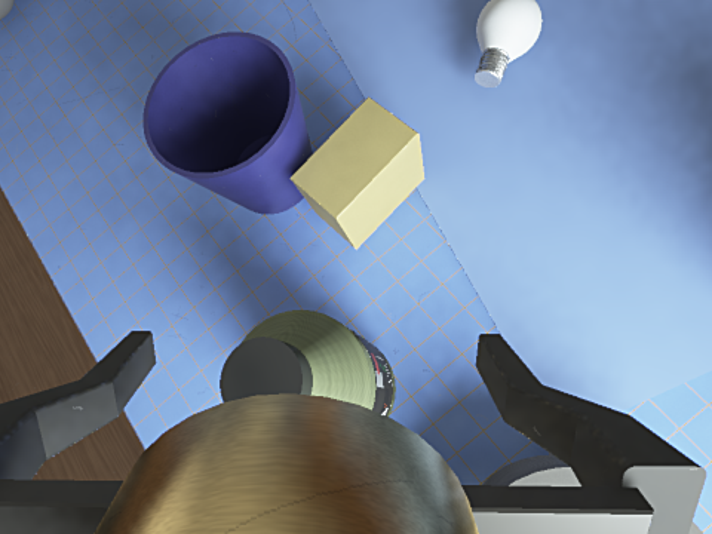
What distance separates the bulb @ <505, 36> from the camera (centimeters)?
29.3cm.
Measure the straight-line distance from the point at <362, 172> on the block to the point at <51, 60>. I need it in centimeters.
33.3cm.
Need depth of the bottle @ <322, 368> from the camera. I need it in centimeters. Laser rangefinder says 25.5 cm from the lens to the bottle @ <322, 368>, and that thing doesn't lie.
25.5cm.
